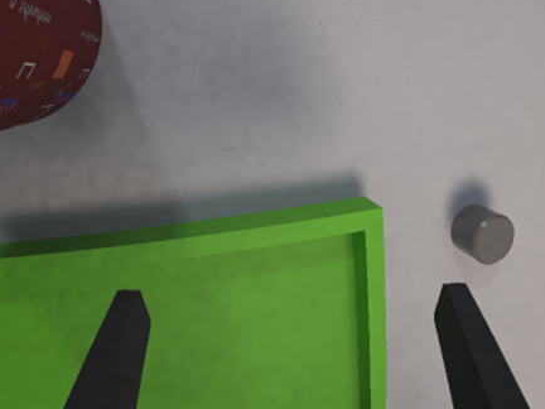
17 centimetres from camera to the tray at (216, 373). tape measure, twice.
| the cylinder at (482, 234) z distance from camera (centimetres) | 15.7 |
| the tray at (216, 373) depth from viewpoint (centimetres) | 17 |
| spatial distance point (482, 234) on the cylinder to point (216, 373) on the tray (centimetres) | 11 |
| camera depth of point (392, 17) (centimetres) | 15 |
